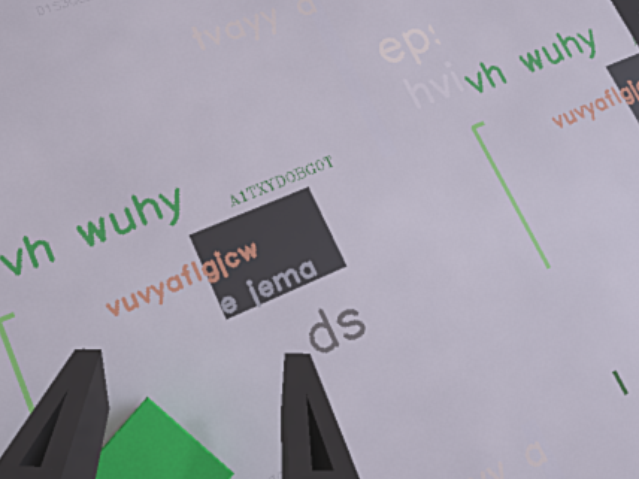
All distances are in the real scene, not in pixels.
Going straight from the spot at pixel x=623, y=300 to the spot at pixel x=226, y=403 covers 133 mm.
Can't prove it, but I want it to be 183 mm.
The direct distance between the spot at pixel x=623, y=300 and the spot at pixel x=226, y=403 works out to 133 mm.
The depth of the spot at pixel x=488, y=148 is 242 mm.
